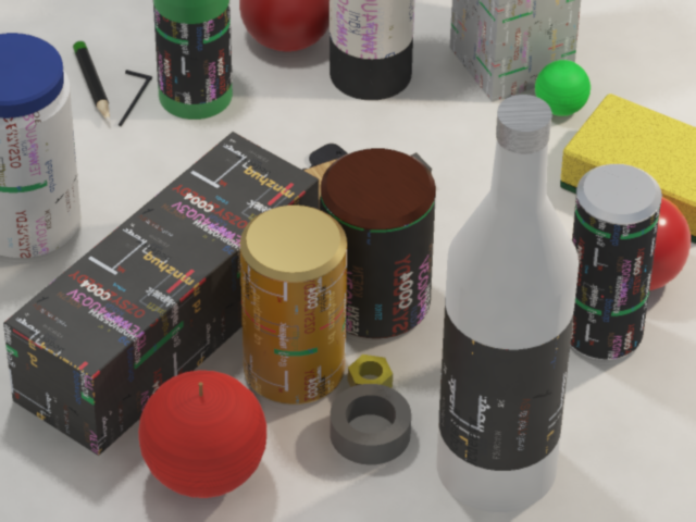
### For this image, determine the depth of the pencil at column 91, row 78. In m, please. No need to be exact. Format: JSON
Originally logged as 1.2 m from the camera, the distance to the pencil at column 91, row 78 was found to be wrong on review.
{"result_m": 1.9}

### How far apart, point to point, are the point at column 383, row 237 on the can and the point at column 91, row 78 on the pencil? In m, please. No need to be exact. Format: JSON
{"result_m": 0.3}

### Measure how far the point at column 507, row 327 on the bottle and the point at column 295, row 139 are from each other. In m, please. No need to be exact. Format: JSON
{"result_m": 0.4}

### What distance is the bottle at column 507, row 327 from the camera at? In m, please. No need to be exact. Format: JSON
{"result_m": 1.5}

